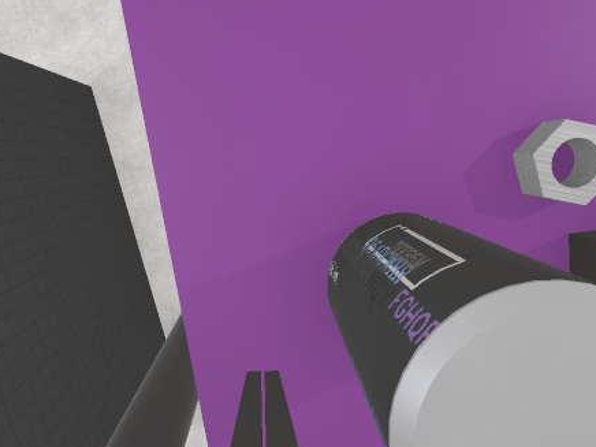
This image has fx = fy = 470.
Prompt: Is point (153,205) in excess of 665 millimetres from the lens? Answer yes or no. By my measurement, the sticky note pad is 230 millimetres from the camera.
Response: yes

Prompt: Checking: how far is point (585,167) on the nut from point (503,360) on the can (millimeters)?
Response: 148 millimetres

